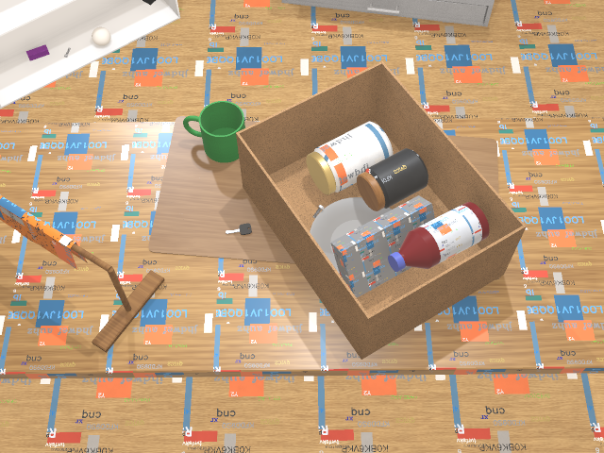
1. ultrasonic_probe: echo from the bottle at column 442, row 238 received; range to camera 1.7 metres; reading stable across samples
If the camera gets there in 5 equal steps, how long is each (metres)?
0.34 metres
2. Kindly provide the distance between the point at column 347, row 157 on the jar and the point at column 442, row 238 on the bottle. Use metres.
0.32 metres
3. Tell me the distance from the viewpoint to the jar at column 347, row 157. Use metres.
1.88 metres
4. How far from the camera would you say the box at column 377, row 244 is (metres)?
1.73 metres
